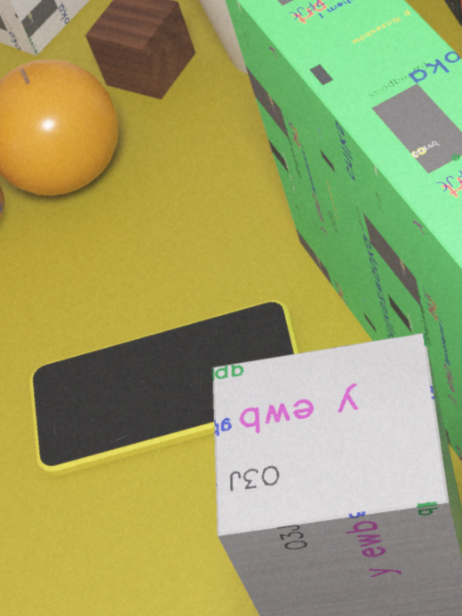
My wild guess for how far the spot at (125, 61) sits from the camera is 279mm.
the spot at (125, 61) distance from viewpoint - 832mm
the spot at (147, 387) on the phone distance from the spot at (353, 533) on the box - 283mm
